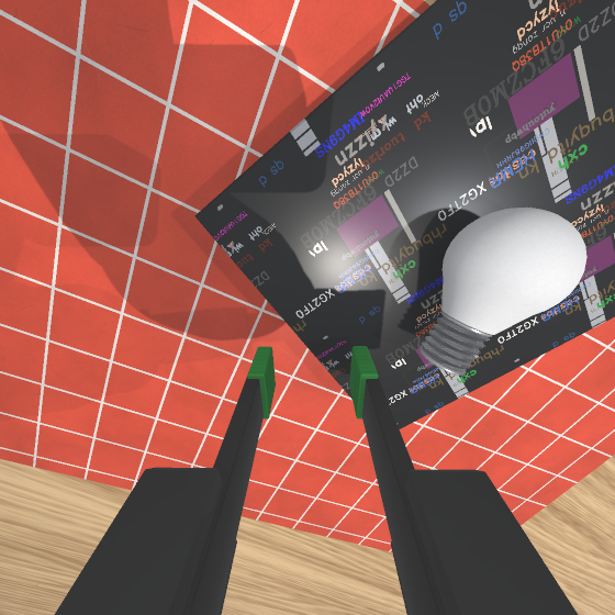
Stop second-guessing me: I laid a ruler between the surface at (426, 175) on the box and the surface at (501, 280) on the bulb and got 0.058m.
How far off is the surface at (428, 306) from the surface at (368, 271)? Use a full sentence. Measured in 3D, the distance from the surface at (368, 271) to the surface at (428, 306) is 0.042m.
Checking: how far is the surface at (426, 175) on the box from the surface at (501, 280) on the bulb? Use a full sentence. Measured point to point, the surface at (426, 175) on the box and the surface at (501, 280) on the bulb are 0.058m apart.
